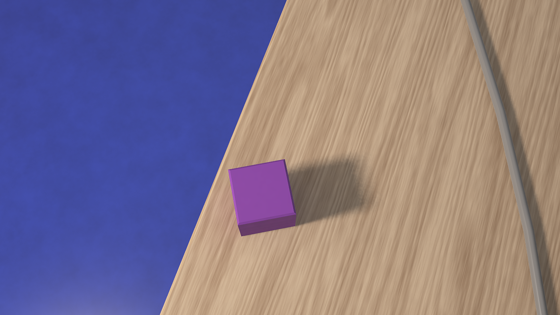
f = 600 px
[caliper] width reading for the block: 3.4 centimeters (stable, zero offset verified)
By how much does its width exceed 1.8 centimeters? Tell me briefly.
Going by the figure you gave, it's 1.6 centimeters.
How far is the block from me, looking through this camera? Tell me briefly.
Depth: 35 centimeters.
